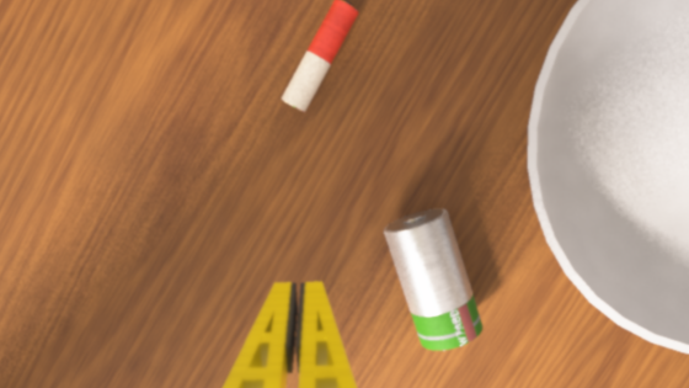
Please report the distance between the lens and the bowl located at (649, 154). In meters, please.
0.229 meters.
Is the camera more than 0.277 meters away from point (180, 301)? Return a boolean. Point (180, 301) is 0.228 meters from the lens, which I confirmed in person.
False.
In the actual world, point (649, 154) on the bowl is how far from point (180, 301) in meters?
0.193 meters.
